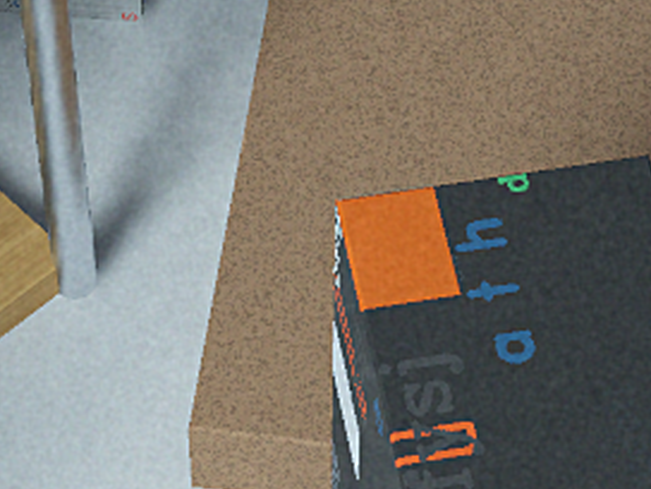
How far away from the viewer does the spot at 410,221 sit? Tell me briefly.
In camera coordinates, the spot at 410,221 has a depth of 0.542 meters.

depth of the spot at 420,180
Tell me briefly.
Seen from the camera, the spot at 420,180 lies at a depth of 0.713 meters.

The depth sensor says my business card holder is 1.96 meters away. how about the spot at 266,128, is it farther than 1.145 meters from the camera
Nope.

